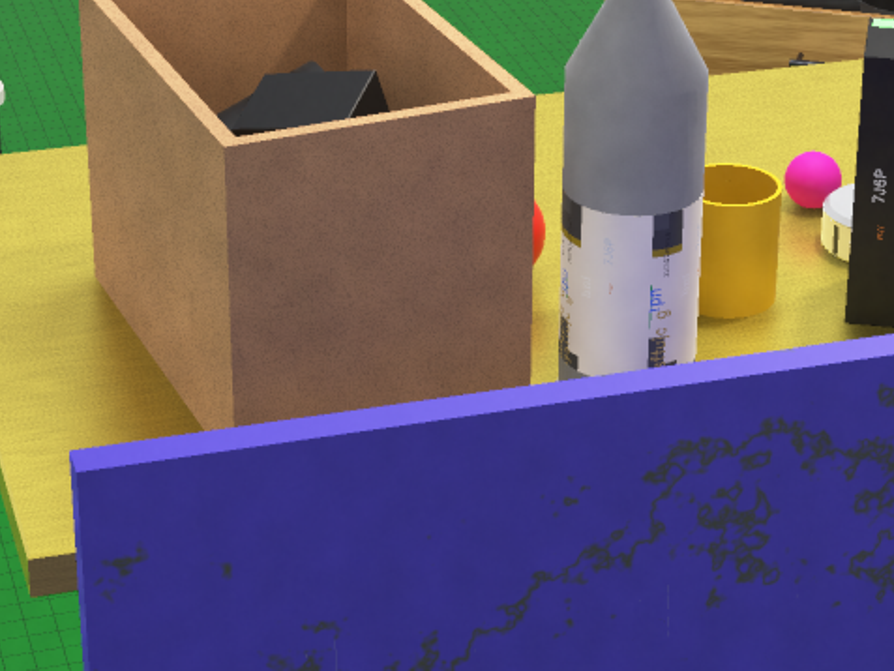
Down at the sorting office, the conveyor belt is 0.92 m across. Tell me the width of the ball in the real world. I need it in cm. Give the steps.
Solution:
Depth: about 201.2 cm
Opposite edges: (792, 198), (831, 160)
Apparent size = sqrt((831 - 792)^2 + (198 - 160)^2) = 54 px
Focal length: about 2710 px
Actual size = depth * apparent size / focal length = 201.2 * 54 / 2710 = 4.0 cm
